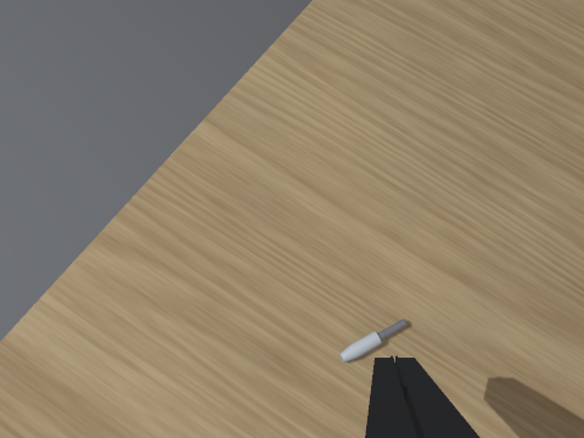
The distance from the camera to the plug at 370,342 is 20.8 cm.
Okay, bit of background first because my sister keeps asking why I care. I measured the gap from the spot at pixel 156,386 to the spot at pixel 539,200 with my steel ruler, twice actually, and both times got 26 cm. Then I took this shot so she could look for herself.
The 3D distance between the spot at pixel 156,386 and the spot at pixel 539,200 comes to 26 cm.
